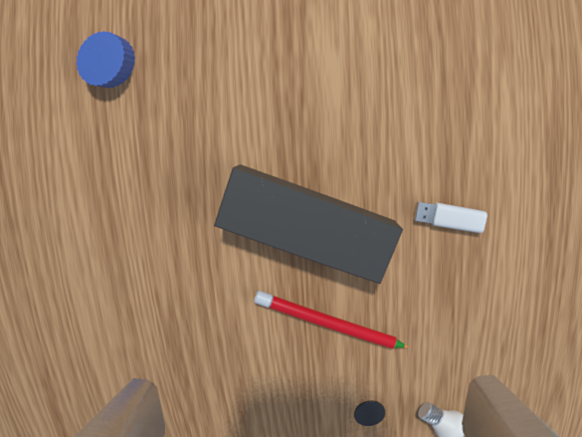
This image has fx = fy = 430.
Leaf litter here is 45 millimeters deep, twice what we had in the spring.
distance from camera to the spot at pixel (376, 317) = 283 millimeters.
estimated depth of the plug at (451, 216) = 258 millimeters.
